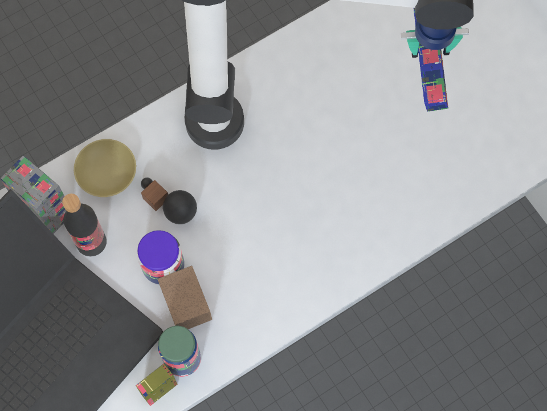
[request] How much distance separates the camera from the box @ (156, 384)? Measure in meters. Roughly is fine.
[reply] 2.2
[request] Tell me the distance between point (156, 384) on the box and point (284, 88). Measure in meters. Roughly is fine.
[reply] 0.7
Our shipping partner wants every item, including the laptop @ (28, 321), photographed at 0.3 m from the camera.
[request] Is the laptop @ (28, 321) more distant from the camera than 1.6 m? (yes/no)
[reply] Yes
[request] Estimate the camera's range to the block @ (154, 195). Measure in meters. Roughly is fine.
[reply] 2.3
